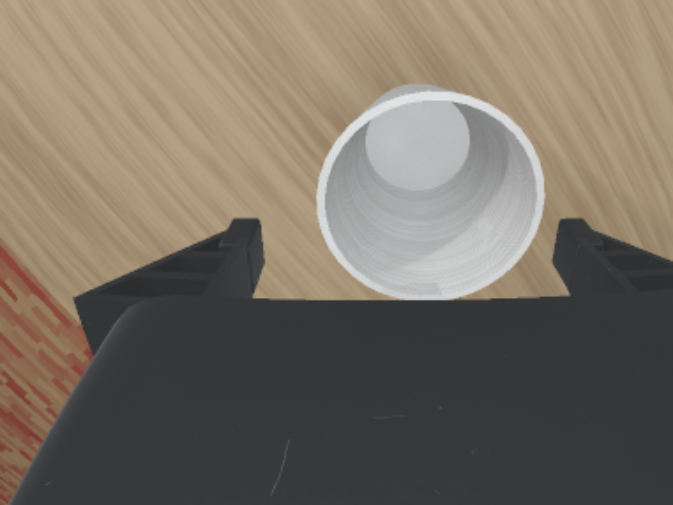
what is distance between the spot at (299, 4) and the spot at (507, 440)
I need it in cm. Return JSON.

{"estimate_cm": 21.3}

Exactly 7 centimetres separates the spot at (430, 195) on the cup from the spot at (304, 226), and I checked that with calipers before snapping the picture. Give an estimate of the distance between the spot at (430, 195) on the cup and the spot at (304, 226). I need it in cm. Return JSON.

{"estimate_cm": 7}

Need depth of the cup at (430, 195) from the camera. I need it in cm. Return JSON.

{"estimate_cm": 25.1}

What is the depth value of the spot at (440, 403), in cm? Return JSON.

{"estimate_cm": 7}

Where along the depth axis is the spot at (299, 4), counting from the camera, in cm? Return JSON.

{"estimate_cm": 21.8}

